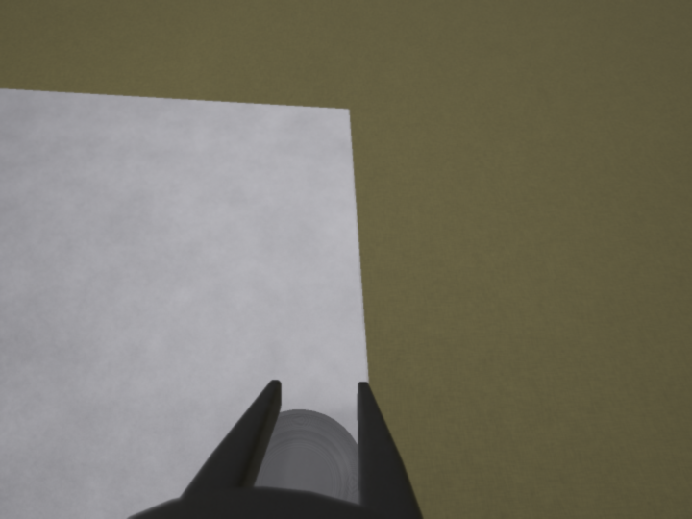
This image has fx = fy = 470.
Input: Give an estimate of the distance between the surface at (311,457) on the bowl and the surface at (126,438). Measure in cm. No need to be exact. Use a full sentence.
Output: The vector from the surface at (311,457) on the bowl to the surface at (126,438) has a length of 12cm.
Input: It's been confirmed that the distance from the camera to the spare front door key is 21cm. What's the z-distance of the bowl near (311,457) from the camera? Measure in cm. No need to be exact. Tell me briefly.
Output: The bowl near (311,457) sits 31cm from the camera.
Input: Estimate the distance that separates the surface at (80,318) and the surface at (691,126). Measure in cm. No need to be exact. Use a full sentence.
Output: From the surface at (80,318) to the surface at (691,126) it is 225cm.
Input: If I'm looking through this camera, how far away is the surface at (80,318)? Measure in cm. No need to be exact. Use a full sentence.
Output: The range from the camera to the surface at (80,318) is 36cm.
